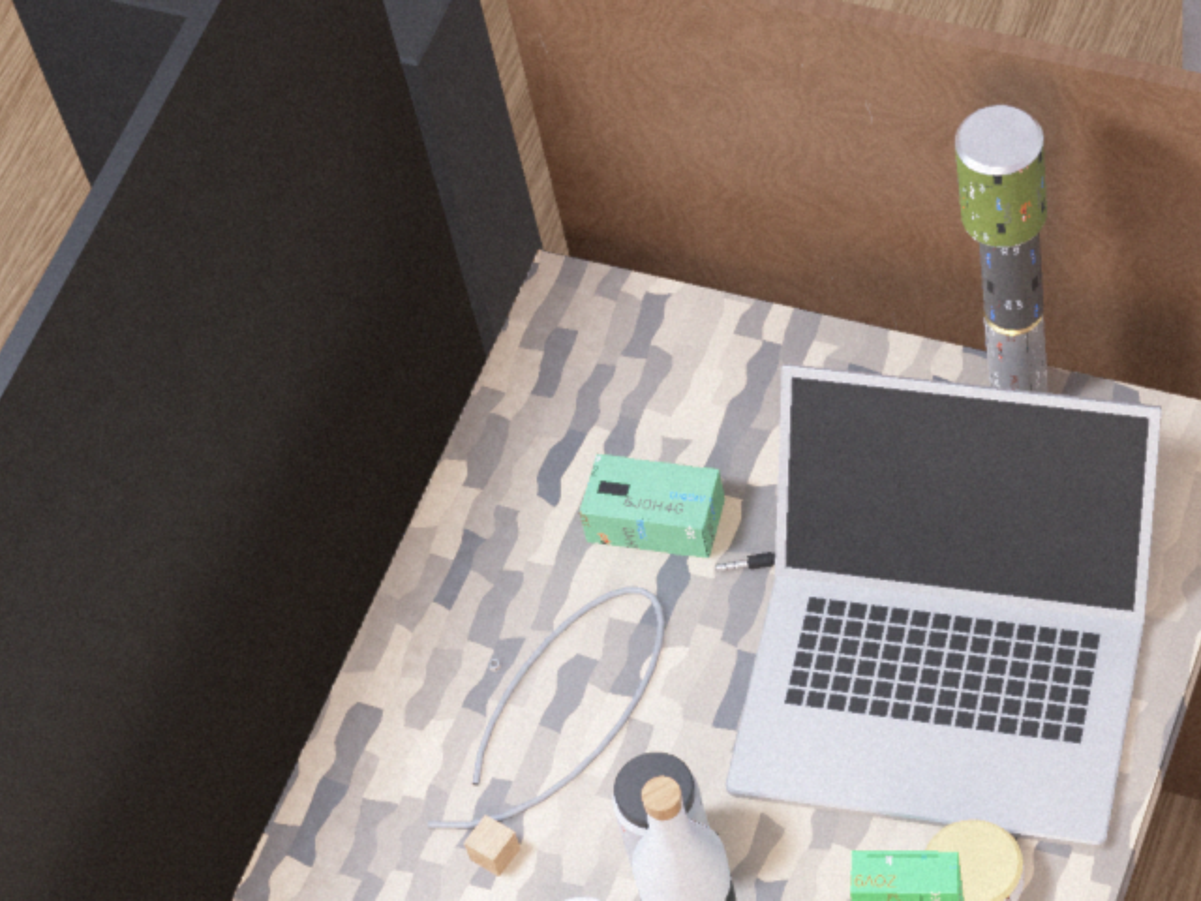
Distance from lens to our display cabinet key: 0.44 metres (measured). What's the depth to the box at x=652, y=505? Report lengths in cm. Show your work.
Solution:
Actual size: about 12.5 cm
Edges: (584, 496), (719, 514)
Size in the image = sqrt((719 - 584)^2 + (514 - 496)^2) = 136 px
Focal length: about 3470 px
Distance from the camera = focal length * actual size / size in the image = 3470 * 12.5 / 136 = 318.9 cm
